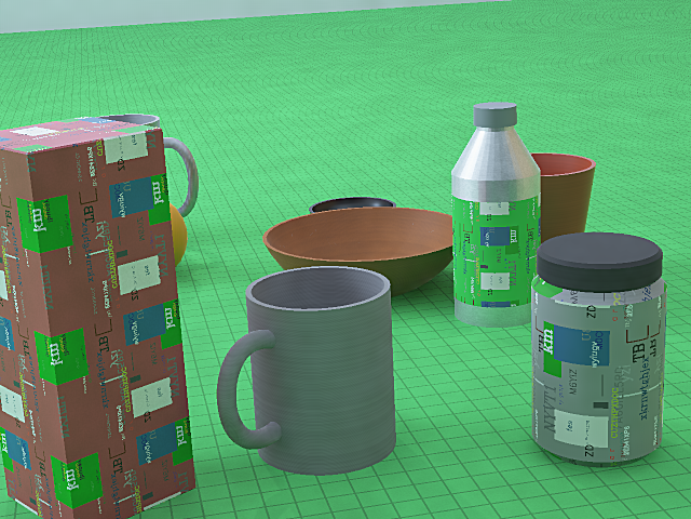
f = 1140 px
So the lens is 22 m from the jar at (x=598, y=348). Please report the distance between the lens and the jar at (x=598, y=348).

It looks closer to 22.4 in, so I'd double-check that 22 m.

